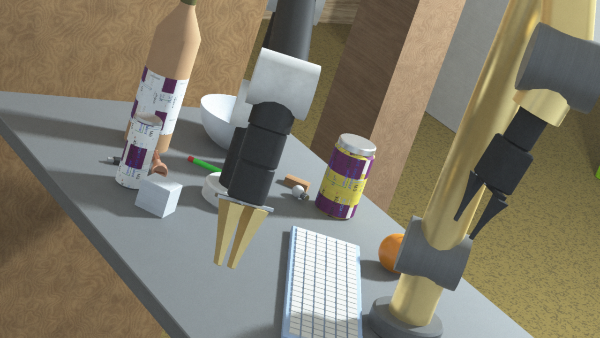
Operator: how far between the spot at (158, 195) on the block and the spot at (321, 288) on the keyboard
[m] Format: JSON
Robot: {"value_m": 0.3}
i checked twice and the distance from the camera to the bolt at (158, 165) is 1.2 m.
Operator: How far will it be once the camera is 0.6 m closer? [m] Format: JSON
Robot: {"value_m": 0.6}
